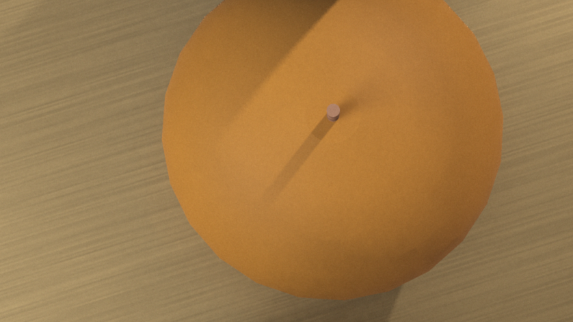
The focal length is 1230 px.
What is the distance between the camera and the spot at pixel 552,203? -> 31 cm.
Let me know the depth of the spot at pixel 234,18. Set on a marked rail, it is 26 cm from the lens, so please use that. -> 26 cm.
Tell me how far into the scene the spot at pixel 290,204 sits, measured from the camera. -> 24.9 cm.
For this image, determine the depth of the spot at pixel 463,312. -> 31.3 cm.
